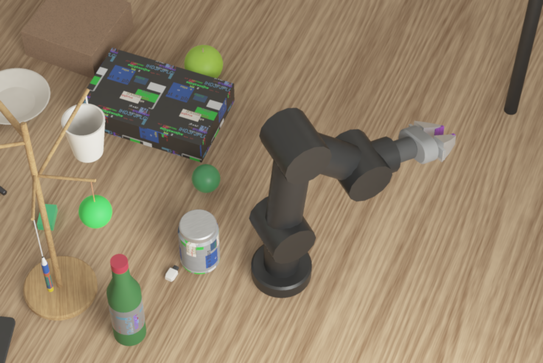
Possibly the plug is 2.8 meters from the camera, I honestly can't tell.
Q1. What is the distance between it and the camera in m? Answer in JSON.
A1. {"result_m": 2.42}

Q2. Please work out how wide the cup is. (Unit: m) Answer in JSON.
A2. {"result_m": 0.06}

